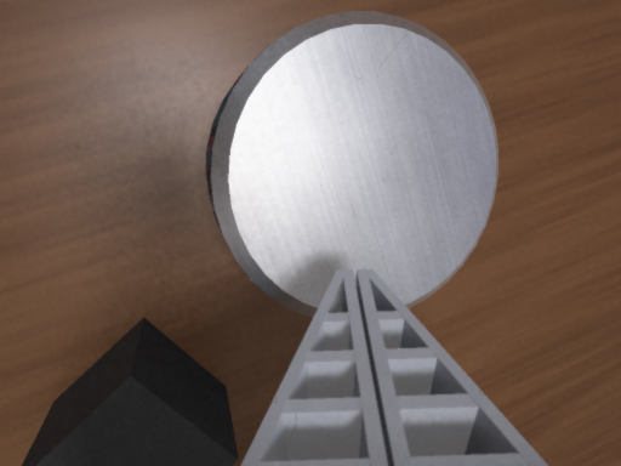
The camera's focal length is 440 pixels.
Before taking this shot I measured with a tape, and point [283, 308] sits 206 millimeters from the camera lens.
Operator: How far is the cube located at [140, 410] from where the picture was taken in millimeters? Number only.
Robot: 144
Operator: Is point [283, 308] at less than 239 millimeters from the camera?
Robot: Yep.
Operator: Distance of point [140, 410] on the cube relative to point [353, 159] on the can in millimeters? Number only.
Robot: 111
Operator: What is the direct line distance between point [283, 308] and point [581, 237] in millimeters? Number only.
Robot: 175
